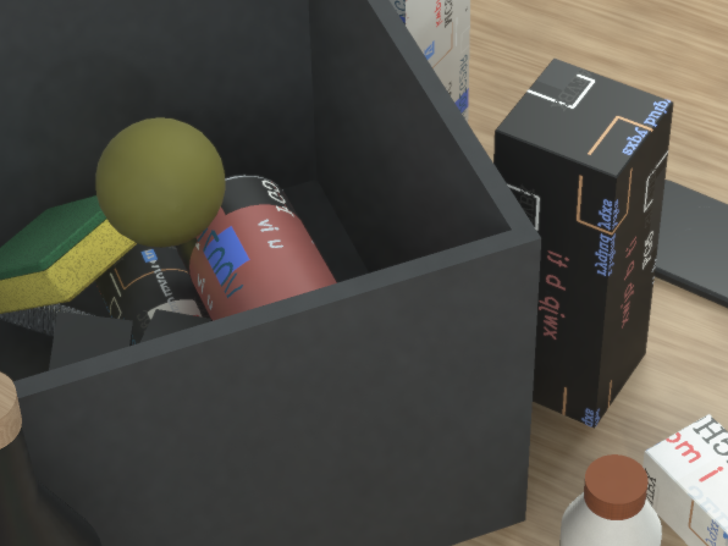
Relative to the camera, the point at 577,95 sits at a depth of 115 cm.
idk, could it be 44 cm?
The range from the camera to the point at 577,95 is 115 cm.
